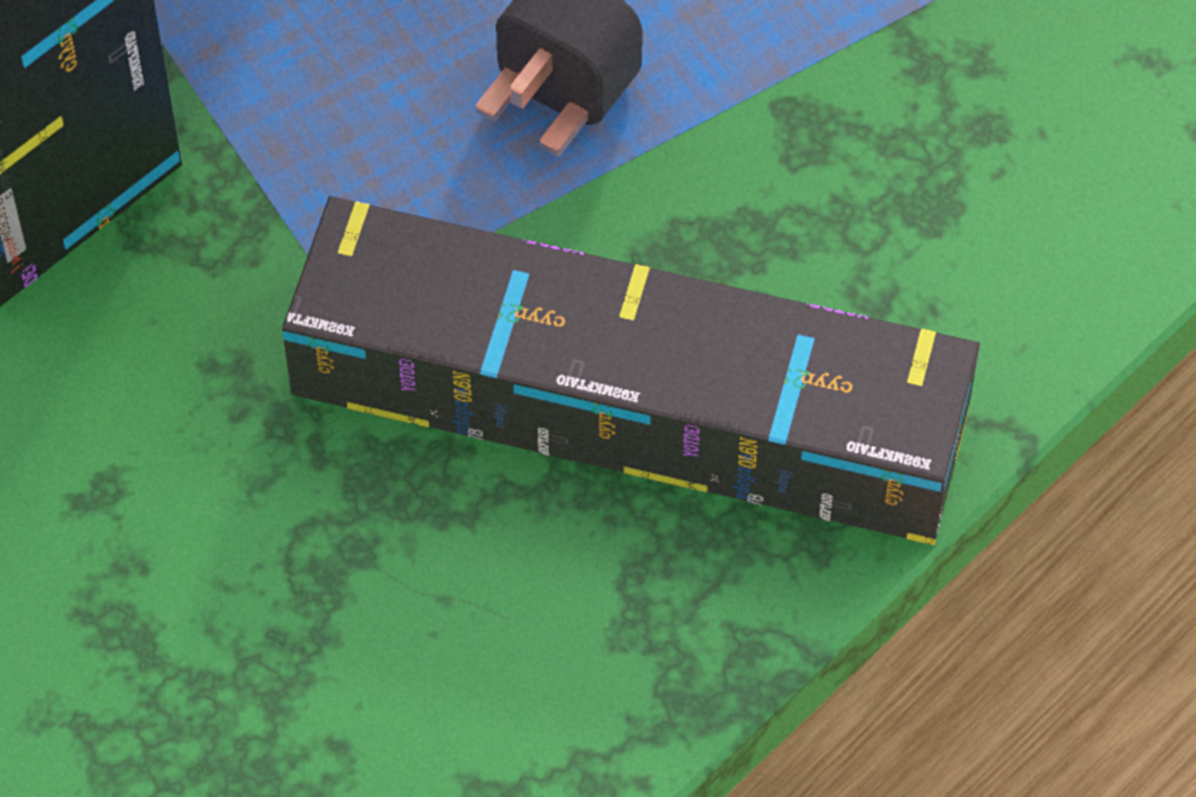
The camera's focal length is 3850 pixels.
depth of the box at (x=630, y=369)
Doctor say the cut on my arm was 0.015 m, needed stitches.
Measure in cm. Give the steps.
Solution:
Physical size: about 5.6 cm
Opposite edges: (602, 467), (648, 268)
Apparent size = sqrt((648 - 602)^2 + (467 - 268)^2) = 204 px
Distance = focal length * physical size / apparent size = 3850 * 5.6 / 204 = 105.7 cm
